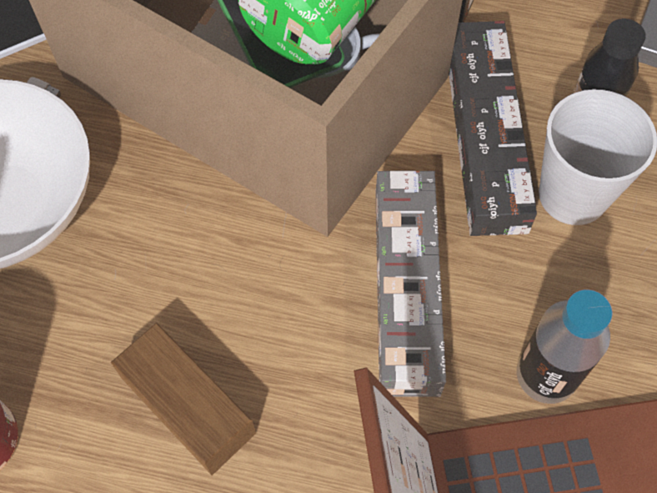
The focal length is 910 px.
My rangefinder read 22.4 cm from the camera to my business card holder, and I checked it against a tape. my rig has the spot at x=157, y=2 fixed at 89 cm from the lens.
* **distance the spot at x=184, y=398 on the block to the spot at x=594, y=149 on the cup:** 40.1 cm
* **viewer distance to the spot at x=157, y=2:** 89 cm
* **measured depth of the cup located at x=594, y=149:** 78.1 cm
